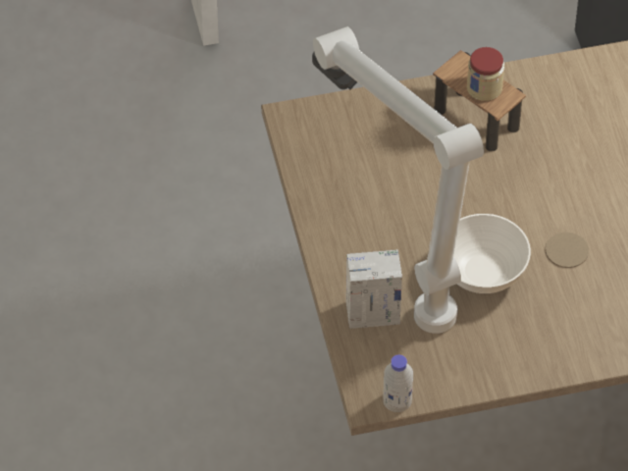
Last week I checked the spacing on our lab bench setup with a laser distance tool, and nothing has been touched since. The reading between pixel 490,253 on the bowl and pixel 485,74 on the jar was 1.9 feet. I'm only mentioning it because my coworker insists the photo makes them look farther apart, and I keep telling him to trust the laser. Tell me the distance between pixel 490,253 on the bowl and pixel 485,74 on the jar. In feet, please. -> 1.9 feet
